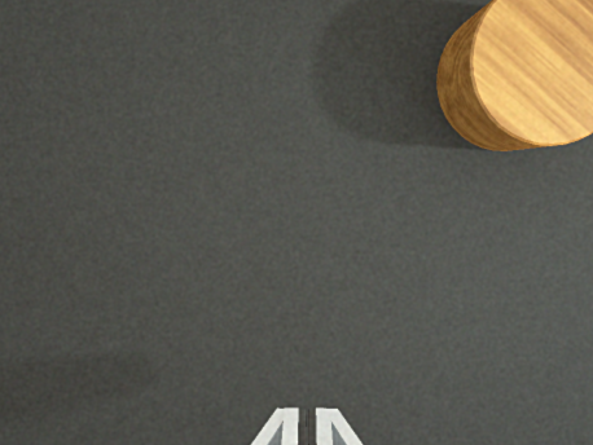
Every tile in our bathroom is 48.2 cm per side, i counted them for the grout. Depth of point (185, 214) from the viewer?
13.7 cm
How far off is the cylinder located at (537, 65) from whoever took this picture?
11.2 cm
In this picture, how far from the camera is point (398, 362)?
14.3 cm
